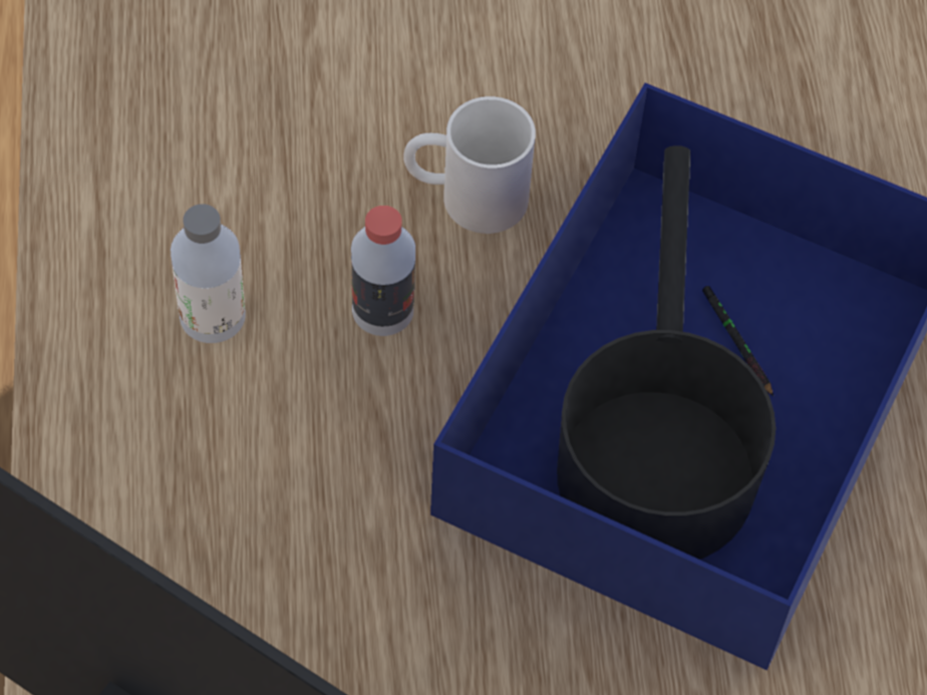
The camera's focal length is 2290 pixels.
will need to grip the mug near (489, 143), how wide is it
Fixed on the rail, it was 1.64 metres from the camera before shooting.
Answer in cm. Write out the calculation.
Depth = 164.0 cm (your figure)
Opposite edges: (444, 199), (531, 120)
Span in the image = √((531 - 444)² + (199 - 120)²) = 118 px
True span = depth × span in the image / focal length = 164.0 × 118 / 2290 = 8.5 cm
